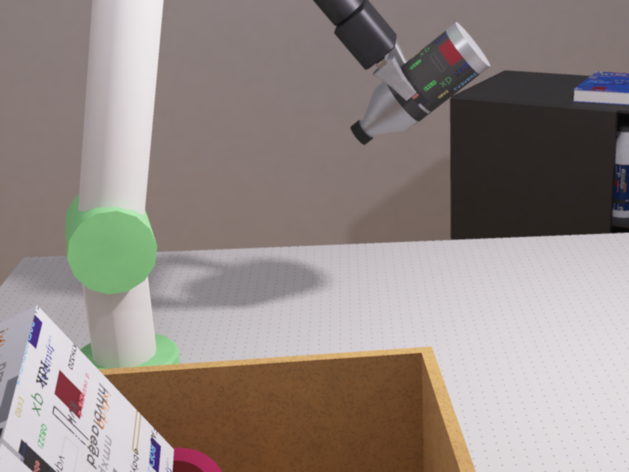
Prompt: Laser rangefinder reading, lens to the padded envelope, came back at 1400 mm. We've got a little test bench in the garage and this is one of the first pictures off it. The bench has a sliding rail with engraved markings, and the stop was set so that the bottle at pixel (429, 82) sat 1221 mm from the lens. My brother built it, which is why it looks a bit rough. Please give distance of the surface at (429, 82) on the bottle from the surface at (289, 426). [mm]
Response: 475

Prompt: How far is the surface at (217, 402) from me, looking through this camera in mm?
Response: 957

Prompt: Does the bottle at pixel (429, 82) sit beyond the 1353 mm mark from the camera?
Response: no

